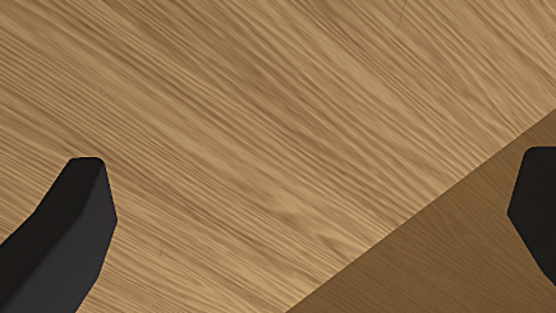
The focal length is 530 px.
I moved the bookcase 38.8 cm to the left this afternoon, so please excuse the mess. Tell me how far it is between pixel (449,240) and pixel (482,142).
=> 144.7 cm
